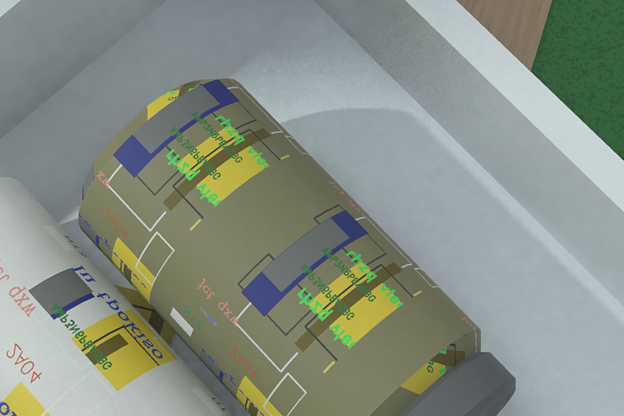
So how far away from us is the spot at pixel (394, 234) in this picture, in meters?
0.56 m

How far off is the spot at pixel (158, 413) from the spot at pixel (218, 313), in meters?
0.03 m

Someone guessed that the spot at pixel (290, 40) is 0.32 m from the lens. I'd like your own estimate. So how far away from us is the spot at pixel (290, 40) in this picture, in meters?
0.59 m

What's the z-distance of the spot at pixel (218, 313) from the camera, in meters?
0.5 m

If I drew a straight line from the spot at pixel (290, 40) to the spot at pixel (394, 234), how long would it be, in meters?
0.08 m

